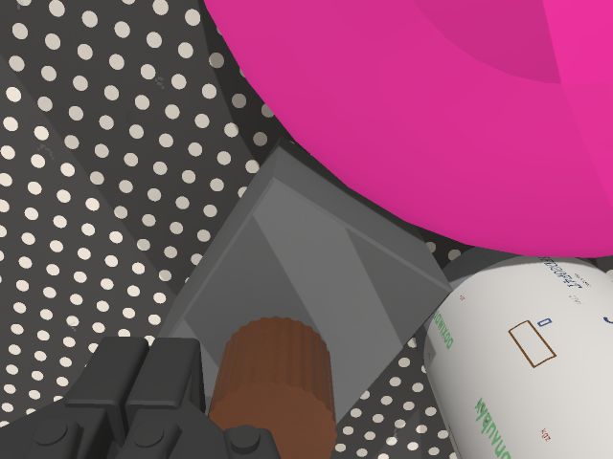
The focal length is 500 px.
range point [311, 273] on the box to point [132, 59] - 0.085 m
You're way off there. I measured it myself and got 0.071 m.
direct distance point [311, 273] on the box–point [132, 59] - 0.071 m
